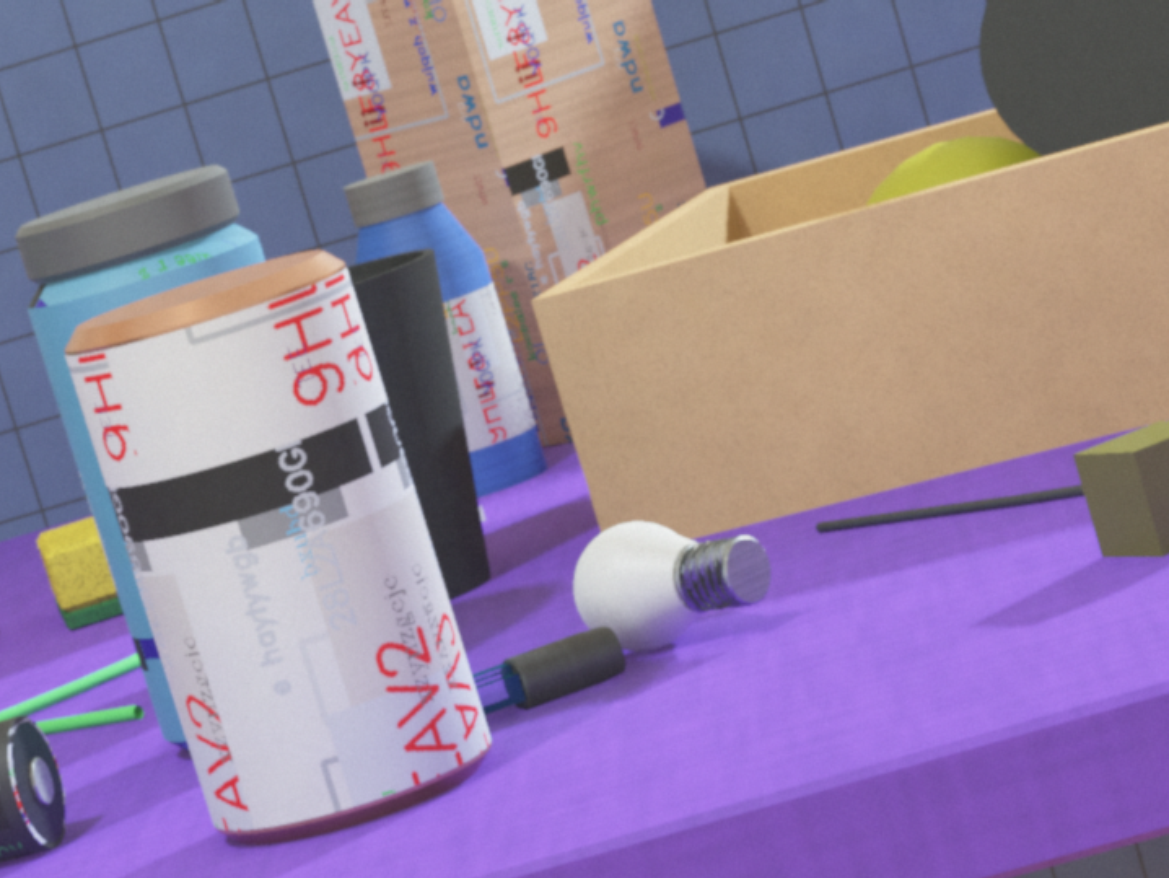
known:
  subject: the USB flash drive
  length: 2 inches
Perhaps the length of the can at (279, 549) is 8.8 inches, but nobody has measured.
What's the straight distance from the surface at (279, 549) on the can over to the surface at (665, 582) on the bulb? Approximately 5.4 inches.
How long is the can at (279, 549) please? Approximately 4.9 inches.
